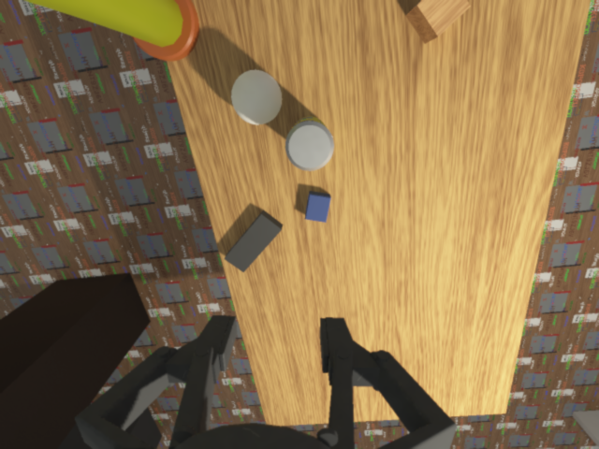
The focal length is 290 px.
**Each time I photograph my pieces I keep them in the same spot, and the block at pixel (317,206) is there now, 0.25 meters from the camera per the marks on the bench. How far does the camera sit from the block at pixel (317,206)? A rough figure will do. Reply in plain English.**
It's 0.25 meters away.

